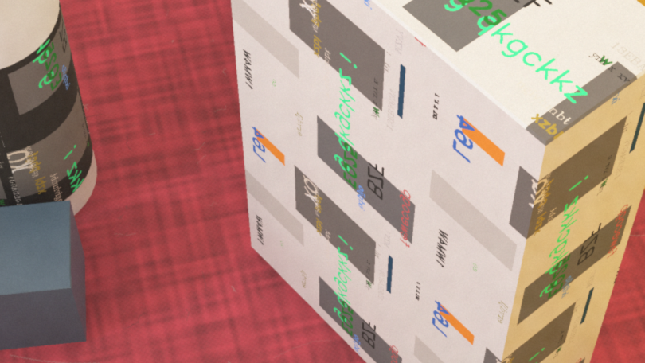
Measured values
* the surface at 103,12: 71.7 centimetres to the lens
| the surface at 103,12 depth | 71.7 centimetres. |
